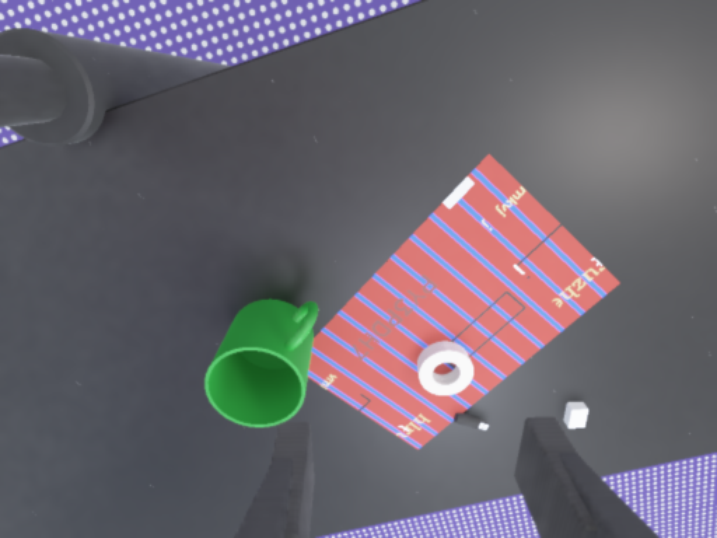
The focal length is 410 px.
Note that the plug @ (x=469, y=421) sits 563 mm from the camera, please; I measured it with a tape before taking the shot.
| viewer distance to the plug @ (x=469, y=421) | 563 mm |
